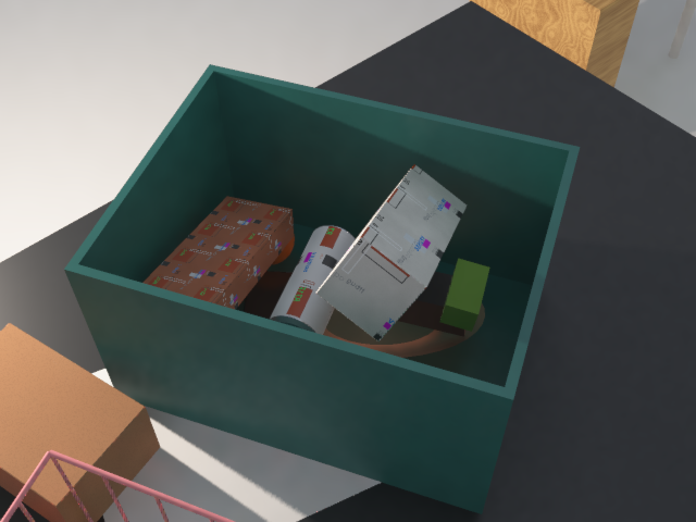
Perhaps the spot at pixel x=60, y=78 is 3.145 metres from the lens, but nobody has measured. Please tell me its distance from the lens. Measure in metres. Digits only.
2.358
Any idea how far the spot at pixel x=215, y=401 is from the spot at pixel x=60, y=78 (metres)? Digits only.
1.754
